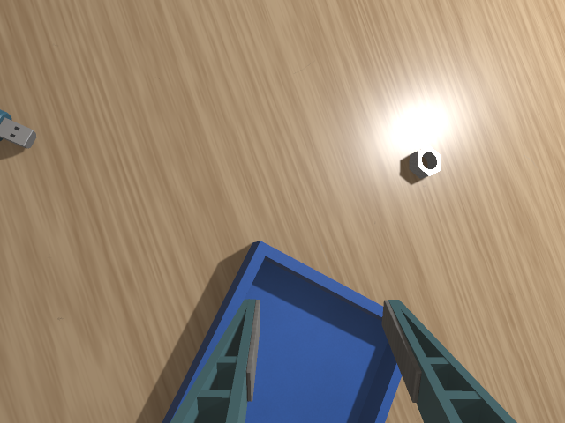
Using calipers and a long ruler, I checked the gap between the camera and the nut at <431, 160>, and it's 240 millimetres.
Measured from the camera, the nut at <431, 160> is 240 millimetres away.
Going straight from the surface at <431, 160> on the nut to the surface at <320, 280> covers 107 millimetres.
